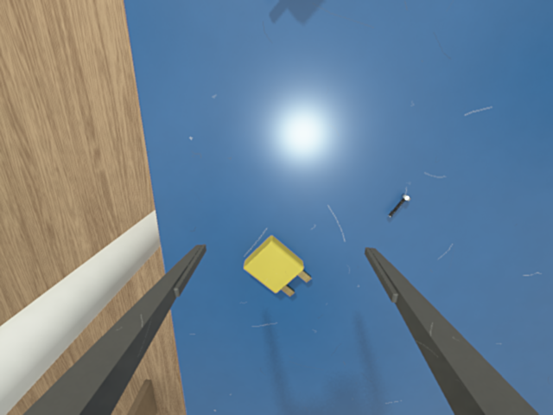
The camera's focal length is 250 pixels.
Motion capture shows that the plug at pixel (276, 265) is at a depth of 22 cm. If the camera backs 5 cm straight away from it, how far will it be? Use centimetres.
It works out to 27 cm.

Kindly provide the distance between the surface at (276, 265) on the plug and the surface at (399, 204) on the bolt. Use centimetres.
The direct distance between the surface at (276, 265) on the plug and the surface at (399, 204) on the bolt works out to 11.9 cm.

